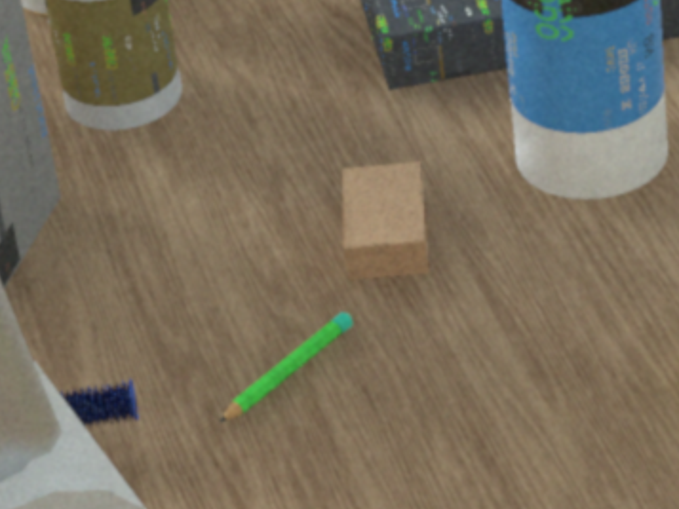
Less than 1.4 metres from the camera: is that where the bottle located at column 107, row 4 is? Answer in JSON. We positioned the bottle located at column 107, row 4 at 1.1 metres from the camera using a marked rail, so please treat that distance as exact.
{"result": true}
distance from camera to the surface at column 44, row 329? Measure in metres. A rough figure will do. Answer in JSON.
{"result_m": 1}
